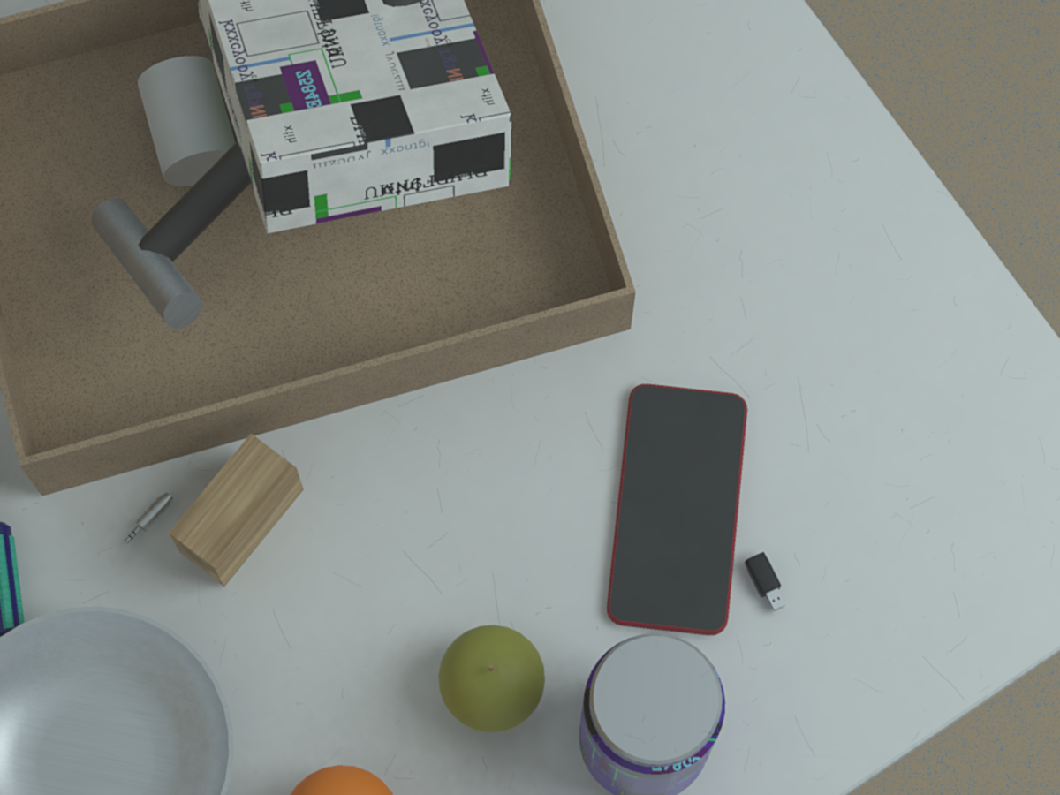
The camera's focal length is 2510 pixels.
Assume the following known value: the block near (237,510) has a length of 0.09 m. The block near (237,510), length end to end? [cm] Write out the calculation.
True size ≈ 9.0 cm (given)
Answer: 9.0 cm
